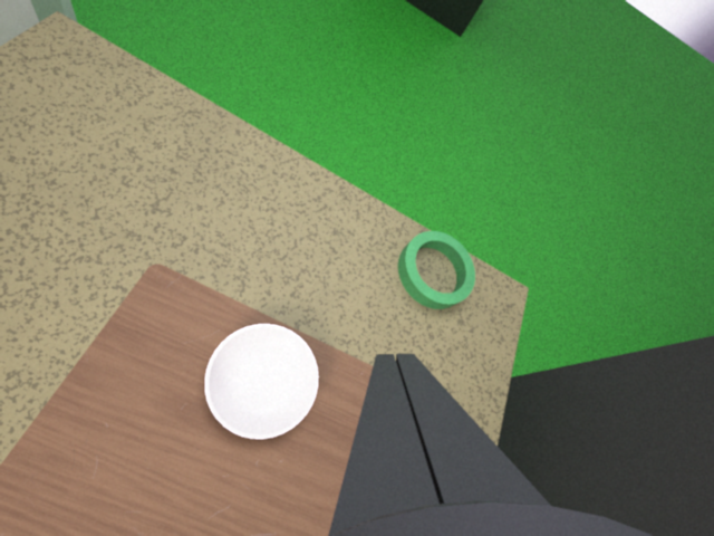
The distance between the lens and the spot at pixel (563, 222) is 2.053 m.
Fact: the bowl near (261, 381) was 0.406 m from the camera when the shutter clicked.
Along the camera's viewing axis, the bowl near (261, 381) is 0.406 m out.
